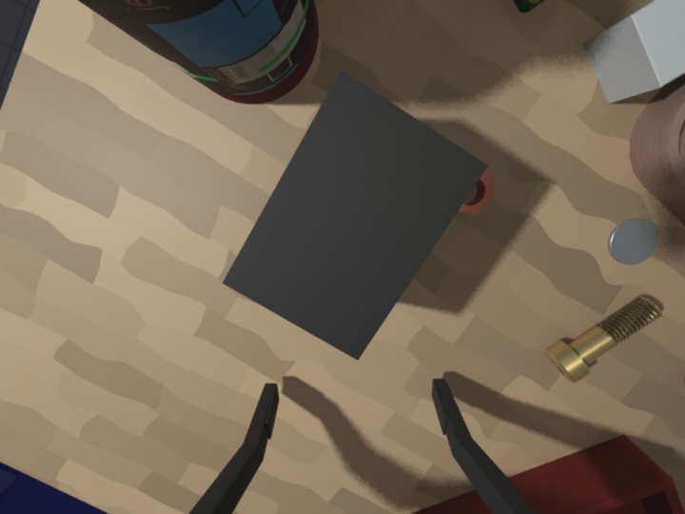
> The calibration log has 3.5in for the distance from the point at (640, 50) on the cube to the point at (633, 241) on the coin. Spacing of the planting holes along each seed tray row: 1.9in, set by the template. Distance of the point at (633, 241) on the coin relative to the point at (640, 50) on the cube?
3.5in
